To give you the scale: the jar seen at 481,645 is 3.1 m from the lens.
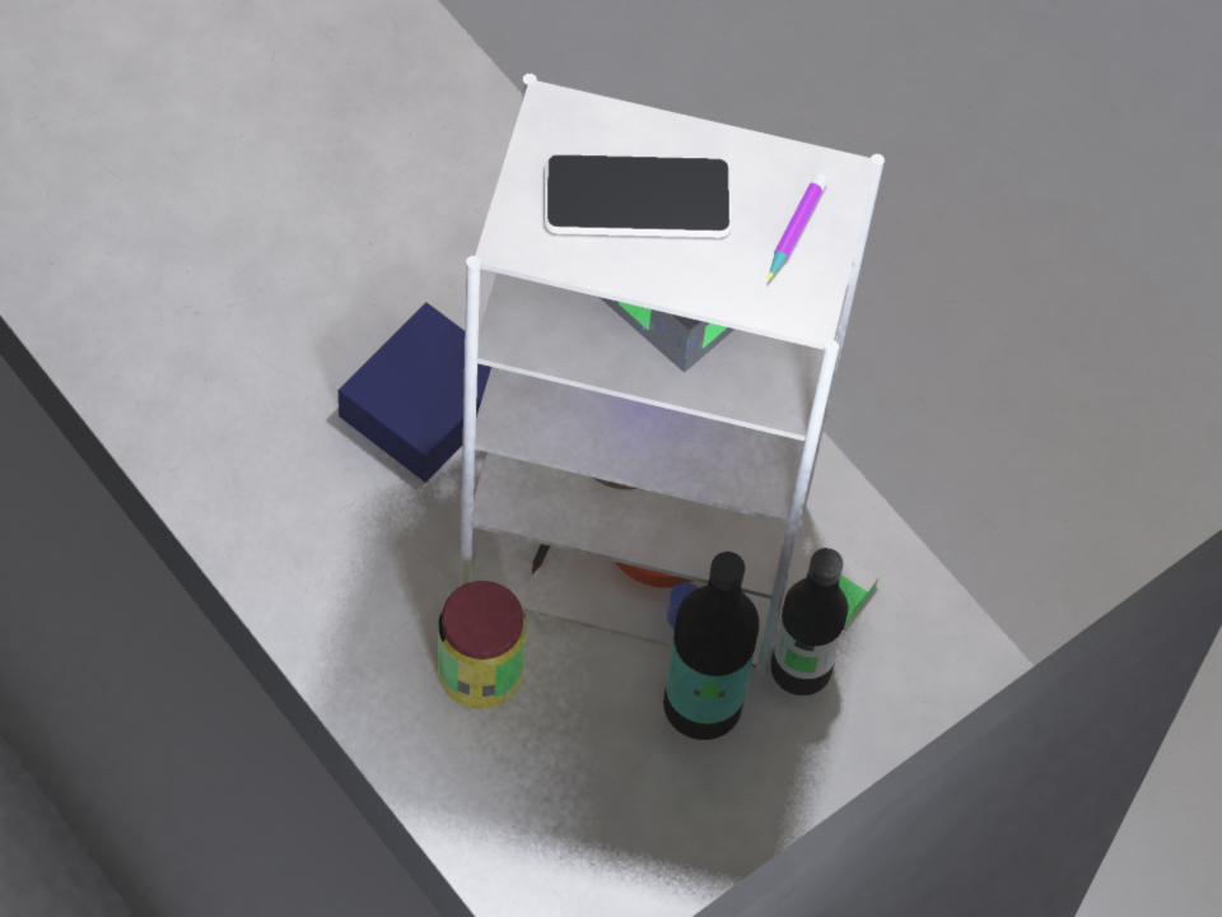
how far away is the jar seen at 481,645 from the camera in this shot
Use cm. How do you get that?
Distance from the camera = 310.0 cm (given)
Answer: 310.0 cm
